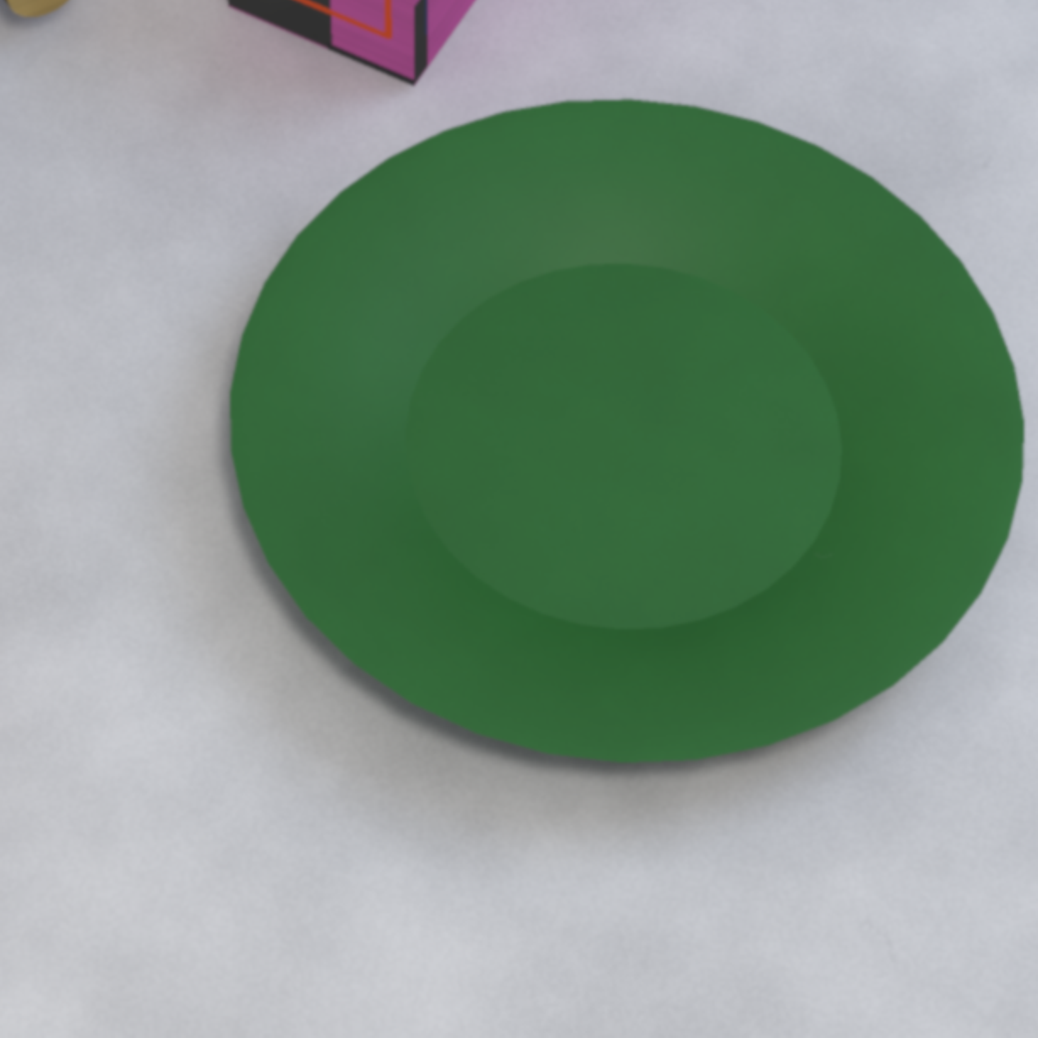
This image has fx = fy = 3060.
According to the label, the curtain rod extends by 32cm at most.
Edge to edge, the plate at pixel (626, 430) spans 14cm.
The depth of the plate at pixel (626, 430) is 56cm.
